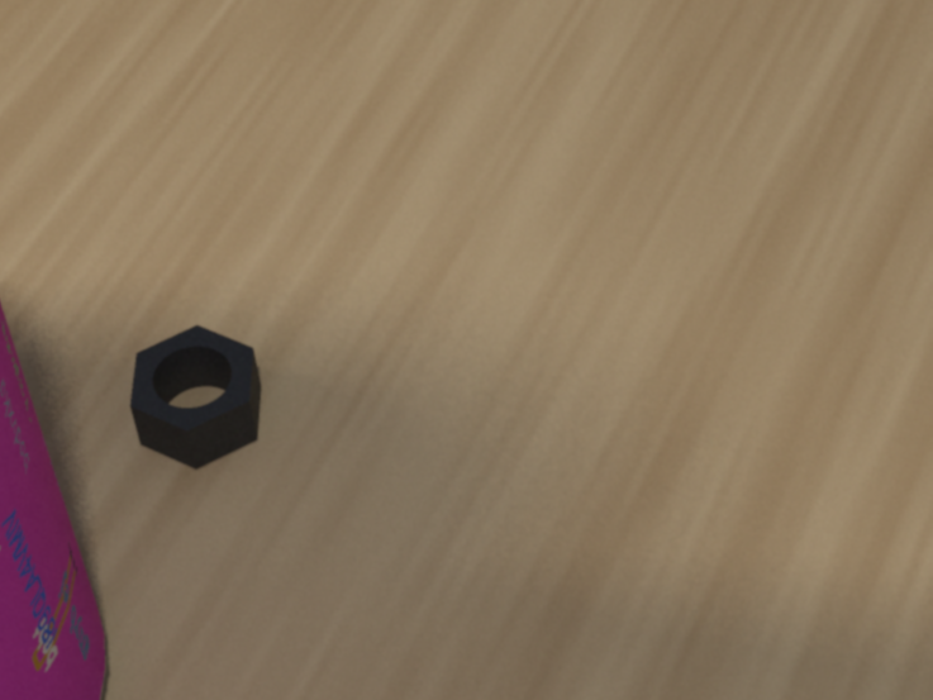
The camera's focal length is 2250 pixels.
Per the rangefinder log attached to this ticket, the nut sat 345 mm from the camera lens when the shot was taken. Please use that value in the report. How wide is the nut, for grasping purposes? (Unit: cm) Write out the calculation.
Distance = 34.5 cm (as stated)
Endpoints: (131, 397), (260, 397)
Apparent span = 260 - 131 = 129 px
Actual span = distance * apparent span / focal length = 34.5 * 129 / 2250 = 2.0 cm
